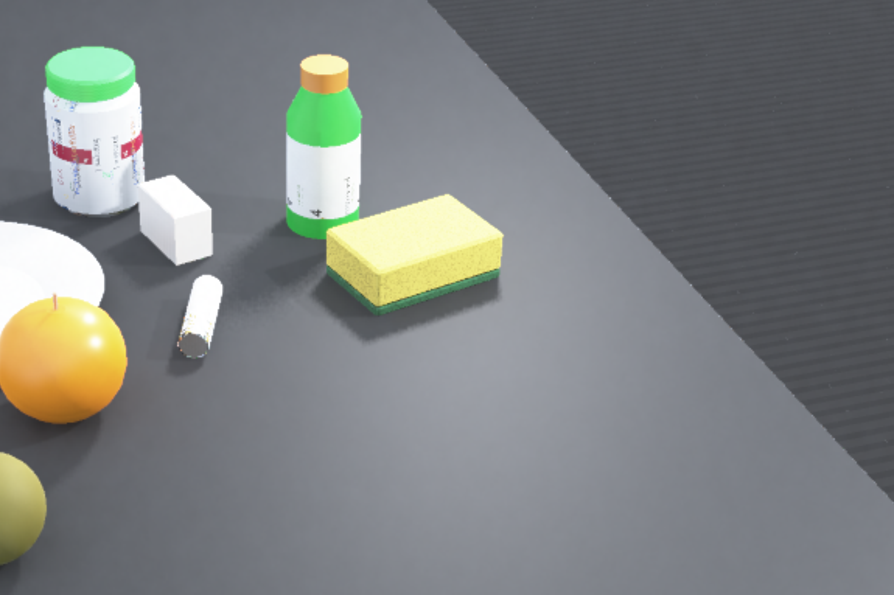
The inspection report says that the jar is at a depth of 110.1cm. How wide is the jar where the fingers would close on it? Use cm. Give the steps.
Distance = 110.1 cm (as stated)
Endpoints: (48, 135), (139, 129)
Size in pixels = √((139 - 48)² + (135 - 129)²) = 91 px
Focal length ≈ 1680 px
Physical size = distance × size in pixels / focal length = 110.1 × 91 / 1680 = 6.0 cm
